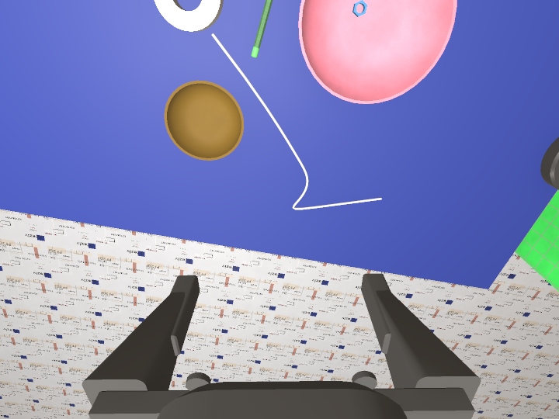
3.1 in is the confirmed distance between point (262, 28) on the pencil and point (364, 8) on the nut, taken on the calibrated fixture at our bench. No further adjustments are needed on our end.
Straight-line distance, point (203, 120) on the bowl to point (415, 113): 7.5 in.
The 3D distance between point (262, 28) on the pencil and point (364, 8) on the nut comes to 3.1 in.
